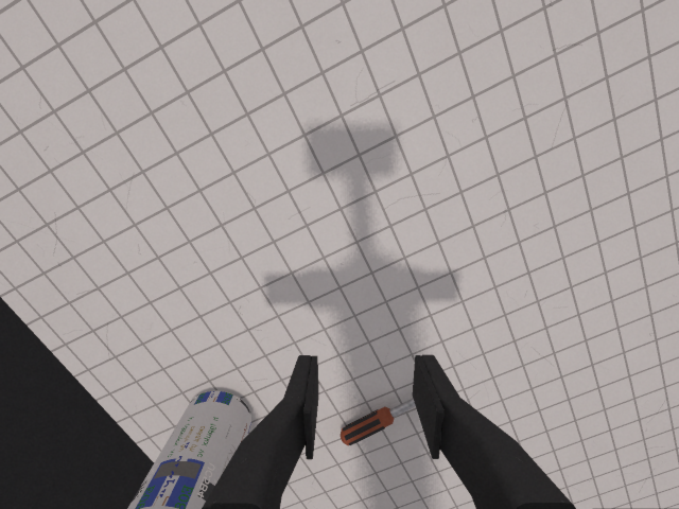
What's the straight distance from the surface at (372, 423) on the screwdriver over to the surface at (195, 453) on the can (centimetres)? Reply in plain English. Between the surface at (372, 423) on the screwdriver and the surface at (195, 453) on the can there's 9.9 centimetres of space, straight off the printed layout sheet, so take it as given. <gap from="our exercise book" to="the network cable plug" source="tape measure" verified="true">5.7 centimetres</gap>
In the real scene, the surface at (372, 423) on the screwdriver and the surface at (195, 453) on the can are separated by 9.9 centimeters, point to point.
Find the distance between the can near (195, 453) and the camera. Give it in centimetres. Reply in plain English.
Along the camera's viewing axis, the can near (195, 453) is 14.4 centimeters out.
